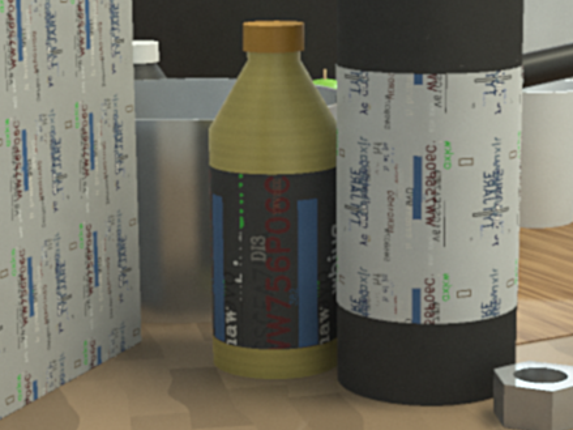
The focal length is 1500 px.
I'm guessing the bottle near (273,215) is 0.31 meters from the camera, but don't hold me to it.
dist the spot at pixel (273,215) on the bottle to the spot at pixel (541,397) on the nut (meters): 0.157
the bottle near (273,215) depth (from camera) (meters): 0.726
